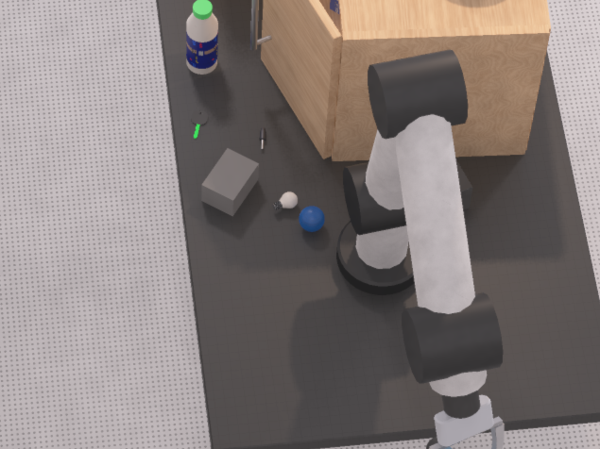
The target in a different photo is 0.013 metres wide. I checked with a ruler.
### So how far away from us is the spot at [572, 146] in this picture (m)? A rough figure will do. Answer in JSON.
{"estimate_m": 5.1}

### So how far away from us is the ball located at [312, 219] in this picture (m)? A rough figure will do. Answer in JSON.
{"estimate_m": 4.1}

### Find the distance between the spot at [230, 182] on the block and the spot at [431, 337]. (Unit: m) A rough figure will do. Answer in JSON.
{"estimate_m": 0.7}

